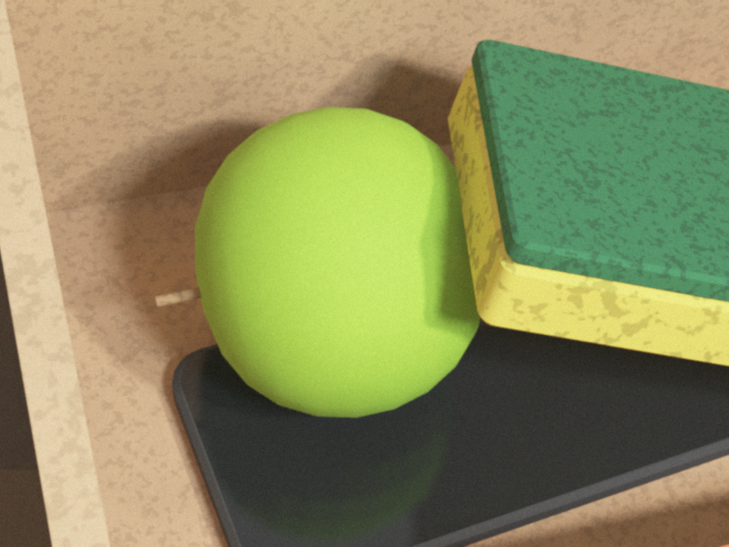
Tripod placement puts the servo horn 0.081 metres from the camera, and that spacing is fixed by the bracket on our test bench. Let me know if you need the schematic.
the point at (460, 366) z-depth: 0.421 metres
